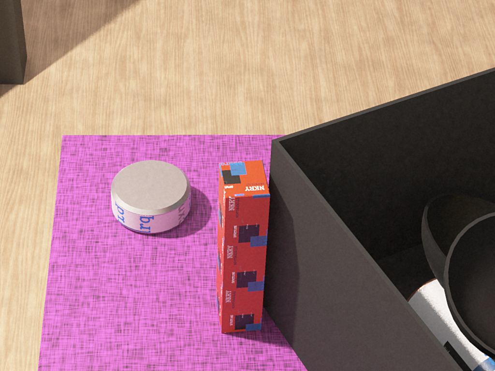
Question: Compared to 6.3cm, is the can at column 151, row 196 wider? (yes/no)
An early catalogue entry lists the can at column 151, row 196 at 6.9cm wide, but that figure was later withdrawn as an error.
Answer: Yes.

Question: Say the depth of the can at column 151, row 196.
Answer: 125.1cm.

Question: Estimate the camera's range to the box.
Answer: 108.1cm.

